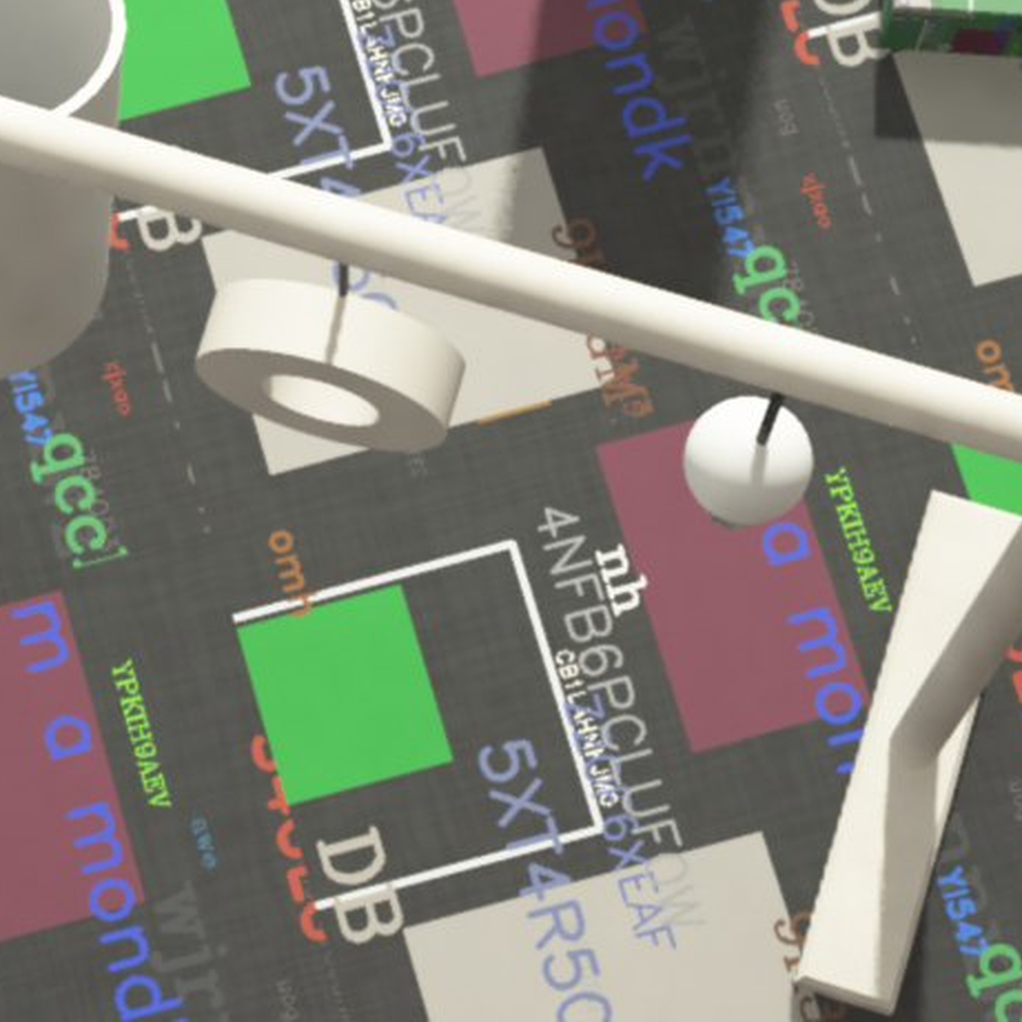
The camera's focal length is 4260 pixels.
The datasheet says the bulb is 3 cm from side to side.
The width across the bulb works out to 3 cm.
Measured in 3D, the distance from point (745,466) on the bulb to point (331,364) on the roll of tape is 10.2 cm.
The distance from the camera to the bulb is 101.5 cm.
